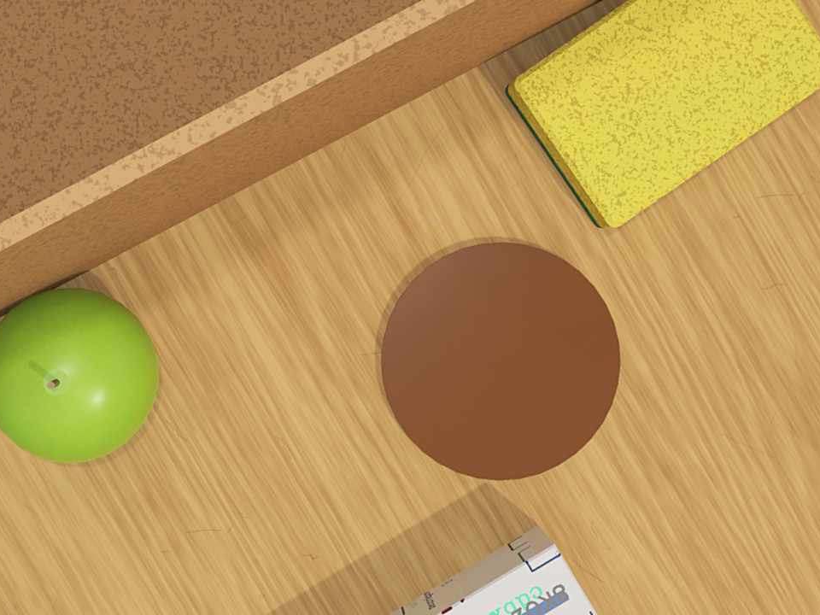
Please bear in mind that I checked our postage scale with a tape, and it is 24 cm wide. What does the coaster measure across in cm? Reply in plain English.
Roughly 9 cm.
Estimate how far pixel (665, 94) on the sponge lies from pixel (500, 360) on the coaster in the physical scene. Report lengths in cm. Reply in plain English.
Approximately 11.5 cm.
